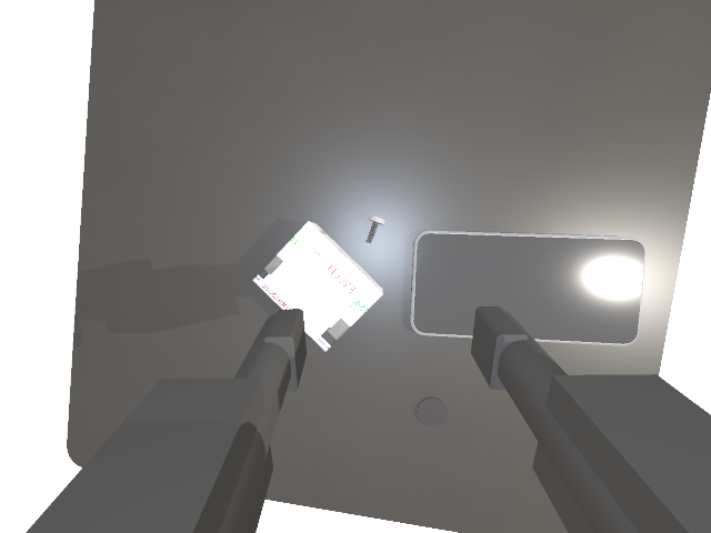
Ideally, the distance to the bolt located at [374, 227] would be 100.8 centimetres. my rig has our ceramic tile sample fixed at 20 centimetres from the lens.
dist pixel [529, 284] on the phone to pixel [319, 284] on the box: 14.7 centimetres.
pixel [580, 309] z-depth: 22.6 centimetres.
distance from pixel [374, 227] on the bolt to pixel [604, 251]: 15.9 centimetres.
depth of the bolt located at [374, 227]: 23.4 centimetres.
